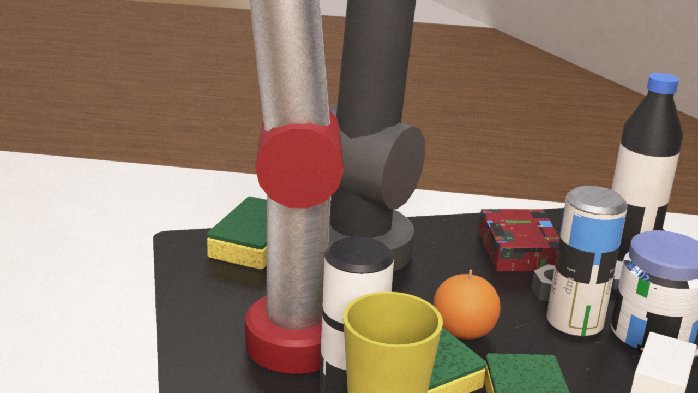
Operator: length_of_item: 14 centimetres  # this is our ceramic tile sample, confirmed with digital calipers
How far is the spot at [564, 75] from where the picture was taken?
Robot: about 450.7 centimetres
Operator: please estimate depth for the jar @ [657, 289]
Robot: about 77.3 centimetres
